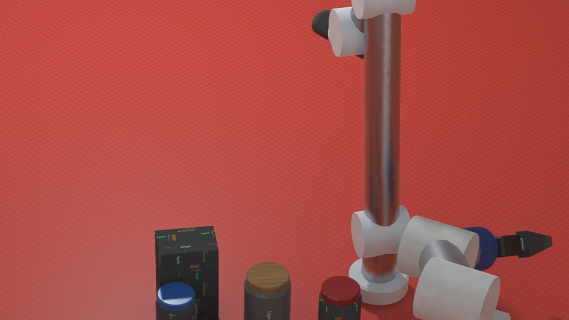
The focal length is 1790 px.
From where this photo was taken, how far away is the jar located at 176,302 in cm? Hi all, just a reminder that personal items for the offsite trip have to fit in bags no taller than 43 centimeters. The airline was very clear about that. Somewhere near 296 centimeters.
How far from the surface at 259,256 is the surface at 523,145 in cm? About 64 centimeters, straight-line.
